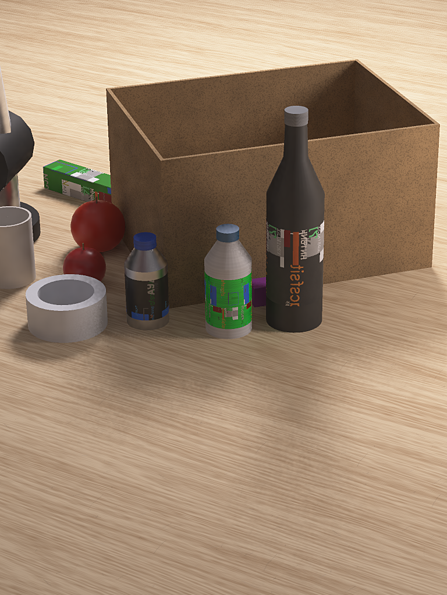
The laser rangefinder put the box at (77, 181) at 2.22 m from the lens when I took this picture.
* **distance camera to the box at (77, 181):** 2.22 m
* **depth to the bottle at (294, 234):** 1.8 m
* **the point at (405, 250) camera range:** 1.99 m
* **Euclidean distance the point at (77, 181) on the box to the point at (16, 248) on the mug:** 0.29 m
